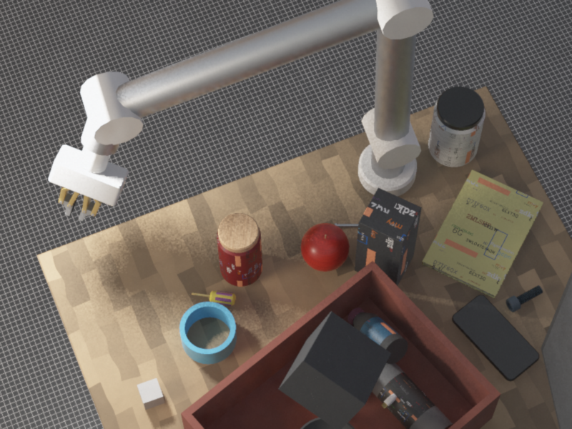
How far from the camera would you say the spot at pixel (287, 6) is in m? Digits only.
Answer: 3.88
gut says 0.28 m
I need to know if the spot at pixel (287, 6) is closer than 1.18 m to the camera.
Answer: Nope
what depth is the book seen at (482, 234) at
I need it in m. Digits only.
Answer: 2.62
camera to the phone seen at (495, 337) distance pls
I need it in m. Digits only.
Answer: 2.54
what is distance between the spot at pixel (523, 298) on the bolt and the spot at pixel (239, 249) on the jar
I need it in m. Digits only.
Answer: 0.49
